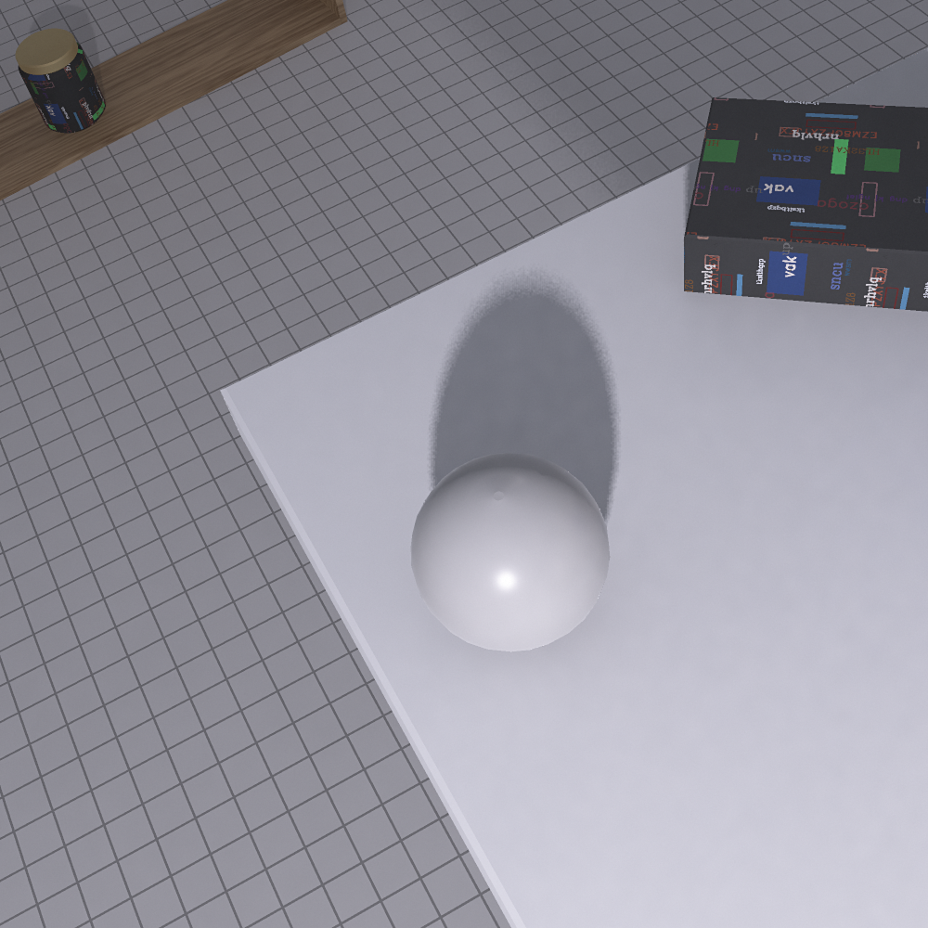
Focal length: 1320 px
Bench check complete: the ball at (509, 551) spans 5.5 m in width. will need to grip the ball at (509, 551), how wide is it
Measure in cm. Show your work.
5.5 m can't be right, so I'll go by the picture.
Depth ≈ 36.6 cm
Opposite edges: (411, 551), (609, 551)
Size in the image = 609 − 411 = 198 px
Physical size = depth × size in the image / focal length = 36.6 × 198 / 1320 = 5.5 cm
